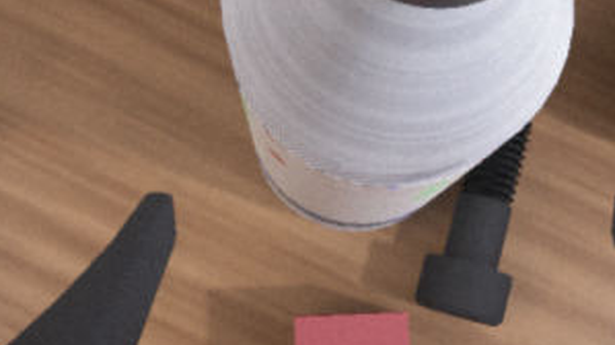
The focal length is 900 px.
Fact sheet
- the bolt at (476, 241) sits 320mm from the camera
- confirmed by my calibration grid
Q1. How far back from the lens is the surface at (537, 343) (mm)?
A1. That's 342mm.

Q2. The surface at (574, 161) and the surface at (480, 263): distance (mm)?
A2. Straight line: 67mm.

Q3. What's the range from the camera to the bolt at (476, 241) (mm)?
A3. 320mm from the camera.

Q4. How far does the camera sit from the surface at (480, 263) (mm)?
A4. 319mm from the camera.

